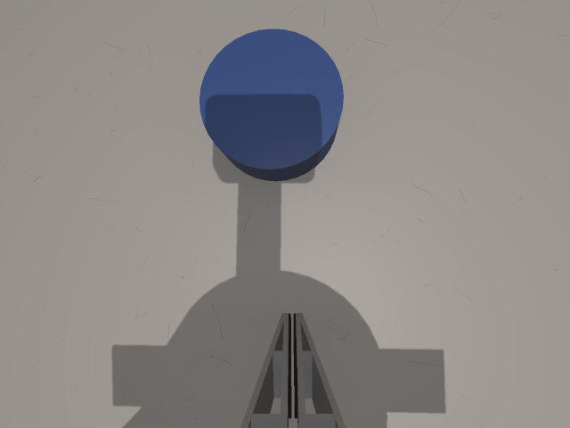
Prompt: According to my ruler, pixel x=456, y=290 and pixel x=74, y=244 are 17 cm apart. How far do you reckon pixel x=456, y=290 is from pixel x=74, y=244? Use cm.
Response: 17

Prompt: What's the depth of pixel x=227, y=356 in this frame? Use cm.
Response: 15.7

